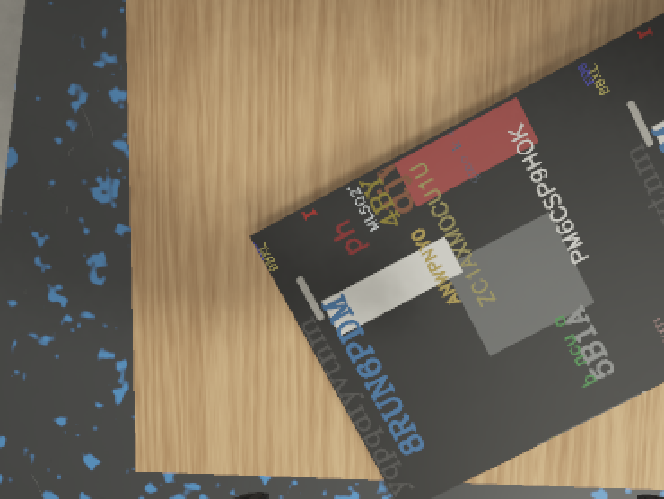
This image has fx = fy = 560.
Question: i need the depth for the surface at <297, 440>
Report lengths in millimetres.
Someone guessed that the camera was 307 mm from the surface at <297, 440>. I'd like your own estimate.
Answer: 269

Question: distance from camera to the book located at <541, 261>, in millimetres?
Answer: 235

